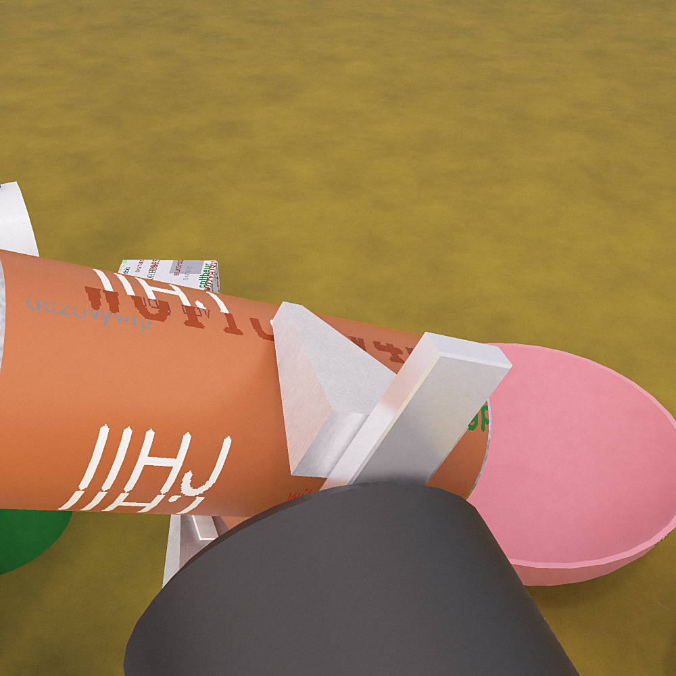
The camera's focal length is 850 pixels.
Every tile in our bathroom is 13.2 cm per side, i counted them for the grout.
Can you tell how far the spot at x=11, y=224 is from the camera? Around 48.2 cm.
